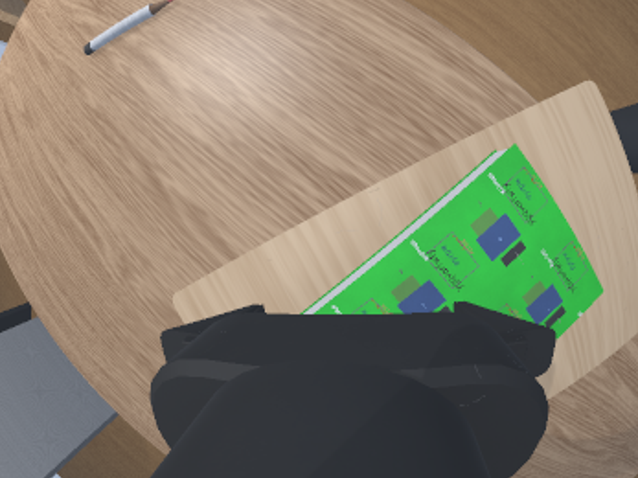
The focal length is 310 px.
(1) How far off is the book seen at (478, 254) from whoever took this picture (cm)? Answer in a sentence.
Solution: It's 17.4 cm away.
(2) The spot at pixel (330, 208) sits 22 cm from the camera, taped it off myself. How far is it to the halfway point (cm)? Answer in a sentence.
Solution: That would be 11 cm.
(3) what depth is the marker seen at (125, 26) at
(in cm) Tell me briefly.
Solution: 22 cm.
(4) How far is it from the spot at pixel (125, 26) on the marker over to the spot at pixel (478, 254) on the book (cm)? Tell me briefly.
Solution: Straight line: 37.8 cm.
